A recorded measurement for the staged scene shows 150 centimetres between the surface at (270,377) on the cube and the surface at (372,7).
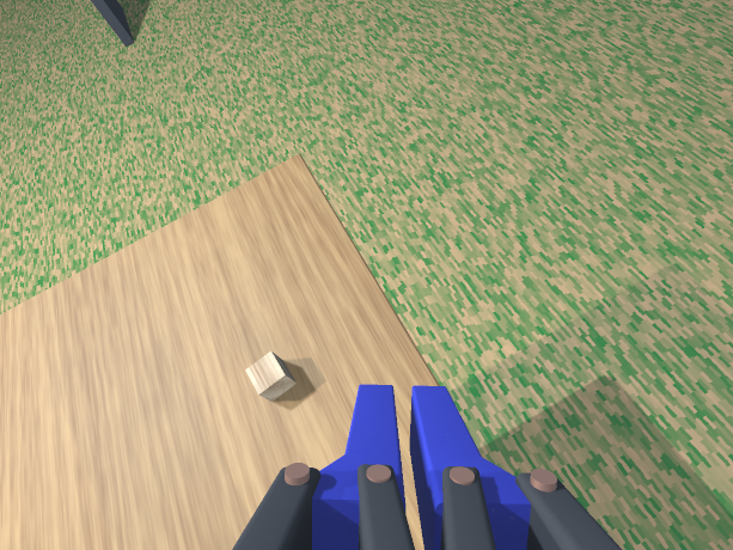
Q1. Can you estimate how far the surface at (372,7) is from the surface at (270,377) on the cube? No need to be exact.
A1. 150 centimetres.

